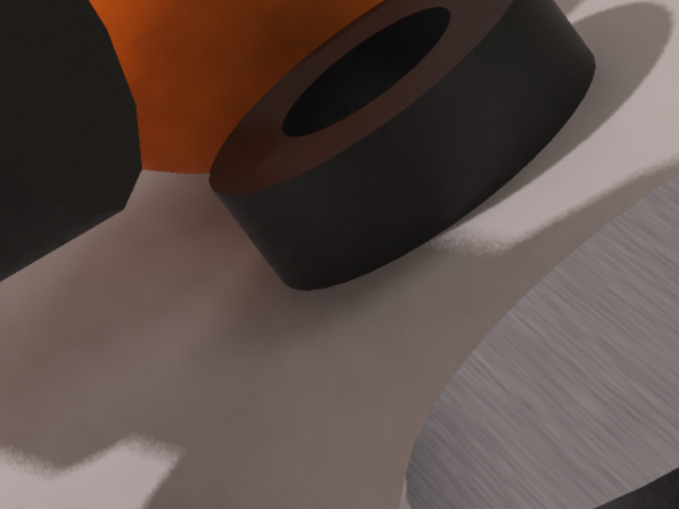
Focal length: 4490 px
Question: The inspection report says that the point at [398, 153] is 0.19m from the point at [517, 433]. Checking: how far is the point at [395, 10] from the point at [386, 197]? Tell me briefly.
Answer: I get 0.053m.

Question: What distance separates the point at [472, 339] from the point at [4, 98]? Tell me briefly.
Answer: 0.075m

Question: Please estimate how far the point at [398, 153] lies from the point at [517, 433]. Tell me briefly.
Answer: I get 0.19m.

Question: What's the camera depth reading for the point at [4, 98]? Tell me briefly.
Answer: 0.618m.

